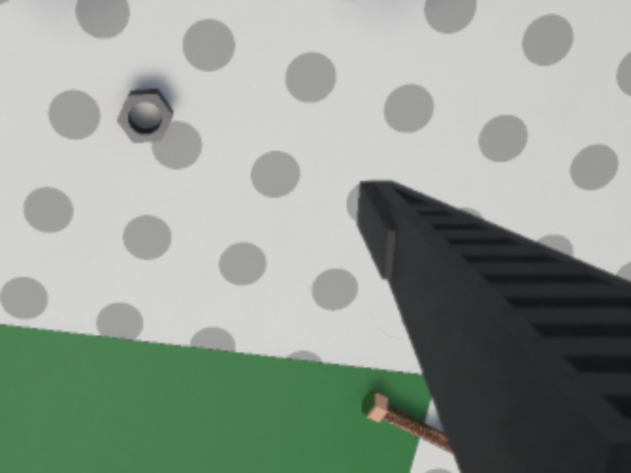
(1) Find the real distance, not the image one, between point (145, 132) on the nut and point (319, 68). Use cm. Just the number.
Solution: 6.1
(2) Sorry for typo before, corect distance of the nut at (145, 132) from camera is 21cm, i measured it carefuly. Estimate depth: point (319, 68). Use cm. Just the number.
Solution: 21.8
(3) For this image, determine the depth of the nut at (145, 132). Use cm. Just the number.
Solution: 21
